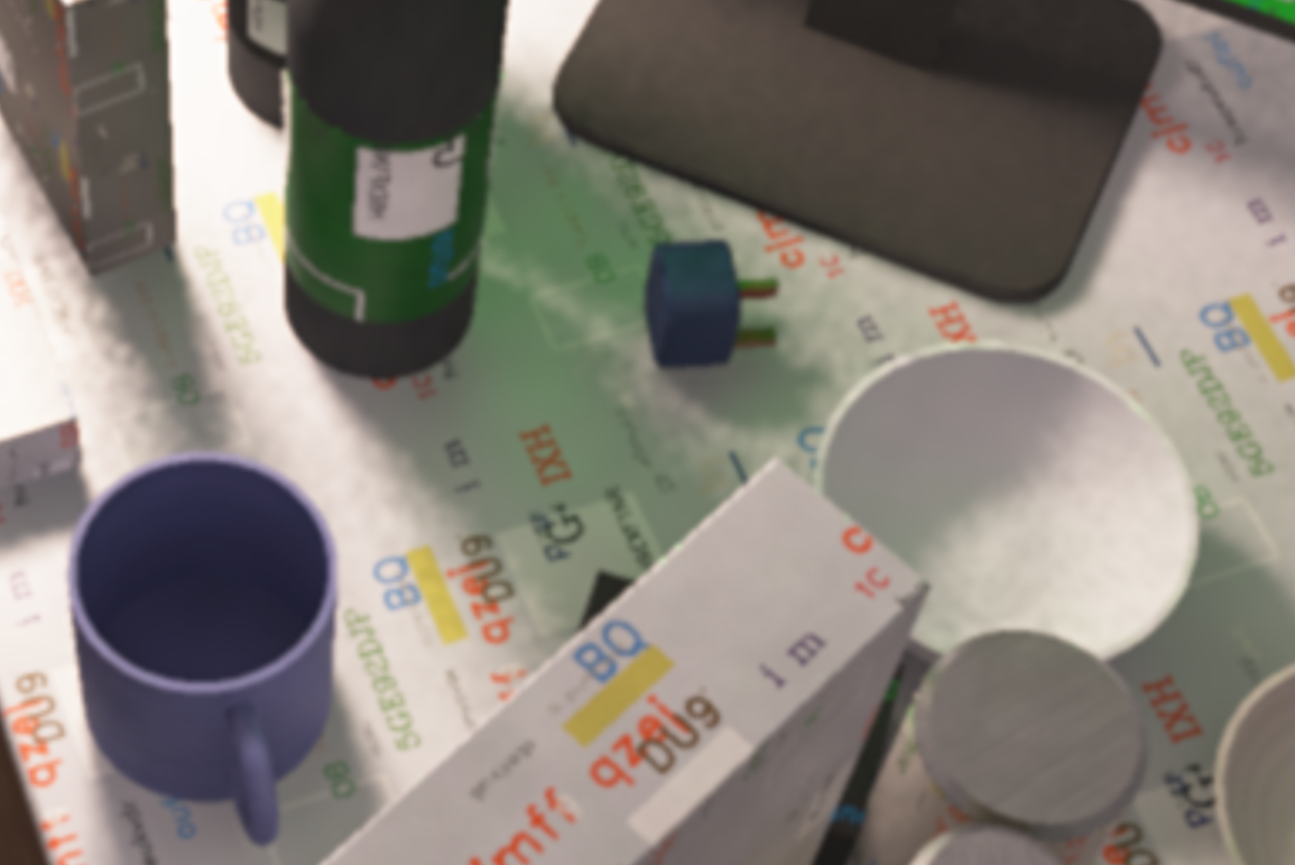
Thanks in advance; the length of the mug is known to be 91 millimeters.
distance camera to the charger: 786 millimeters
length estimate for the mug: 91 millimeters
